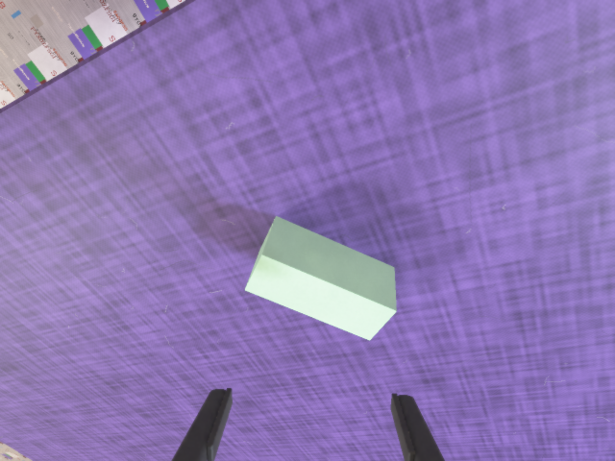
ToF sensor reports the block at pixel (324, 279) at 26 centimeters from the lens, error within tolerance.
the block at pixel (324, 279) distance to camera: 26 centimeters
